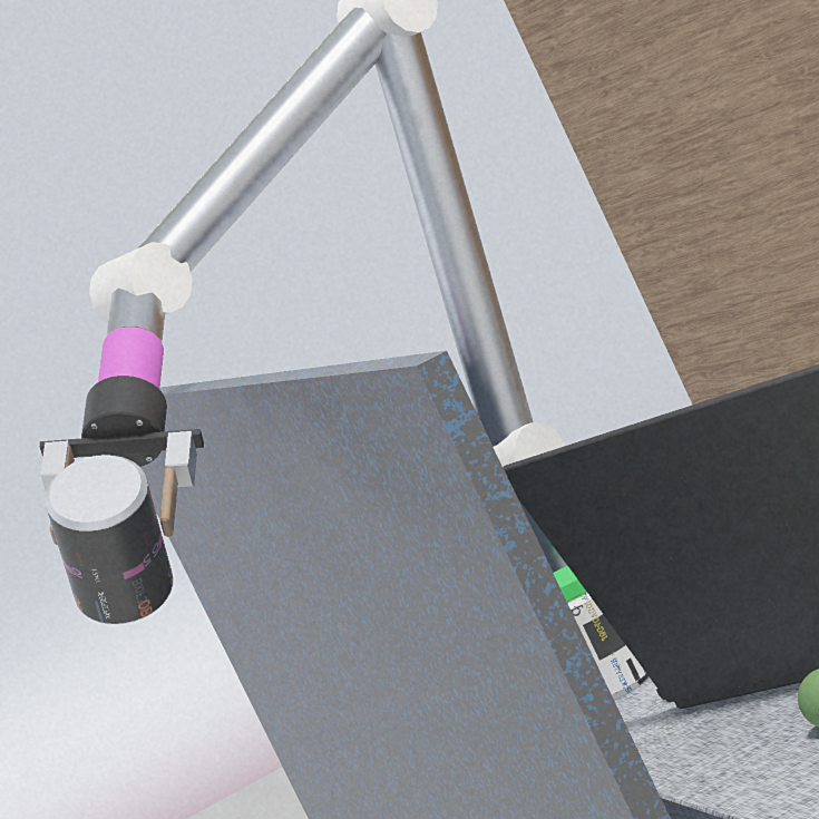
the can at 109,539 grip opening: 0.07 meters
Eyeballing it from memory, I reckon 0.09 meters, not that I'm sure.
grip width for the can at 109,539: 0.07 meters
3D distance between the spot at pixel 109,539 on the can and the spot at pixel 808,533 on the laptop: 0.5 meters
